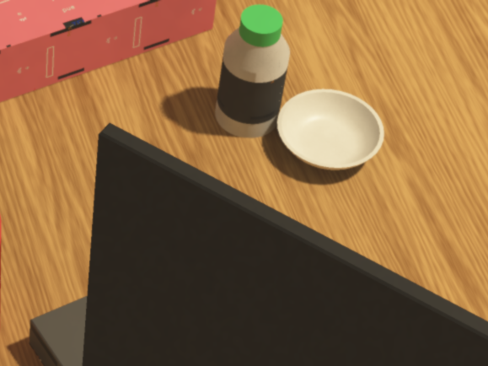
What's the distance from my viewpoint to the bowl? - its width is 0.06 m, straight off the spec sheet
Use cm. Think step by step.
True size ≈ 6.0 cm (your figure)
Endpoints: (277, 120), (383, 138)
Size in pixels = √((383 - 277)² + (138 - 120)²) = 108 px
Focal length ≈ 1810 px
Distance = focal length · true size / size in pixels = 1810 · 6.0 / 108 = 100.6 cm
